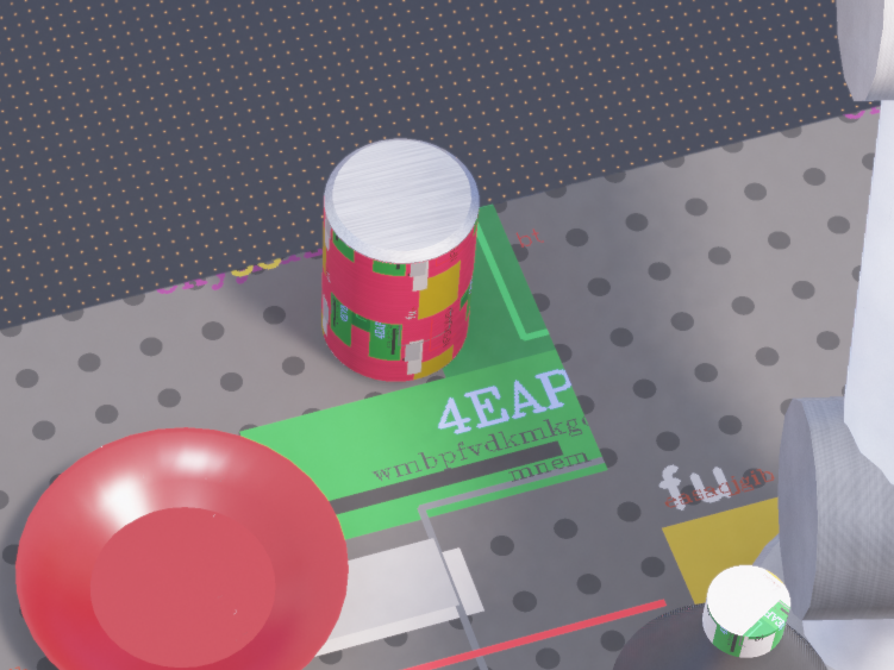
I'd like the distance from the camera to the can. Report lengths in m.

1.5 meters

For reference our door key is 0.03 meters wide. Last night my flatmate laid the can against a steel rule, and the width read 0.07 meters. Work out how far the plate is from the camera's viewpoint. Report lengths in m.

1.49 meters

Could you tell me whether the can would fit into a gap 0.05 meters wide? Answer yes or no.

no

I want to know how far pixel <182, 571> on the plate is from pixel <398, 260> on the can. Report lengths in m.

0.18 meters

